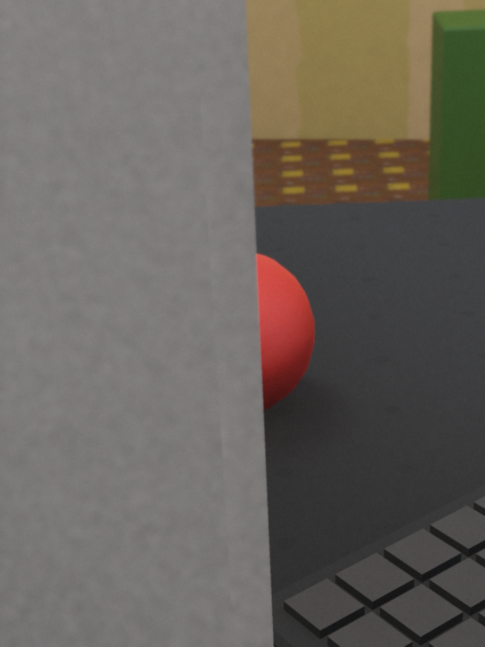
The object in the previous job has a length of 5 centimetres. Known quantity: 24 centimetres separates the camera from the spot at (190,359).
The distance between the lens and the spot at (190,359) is 24 centimetres.
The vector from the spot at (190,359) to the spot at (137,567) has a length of 5 centimetres.
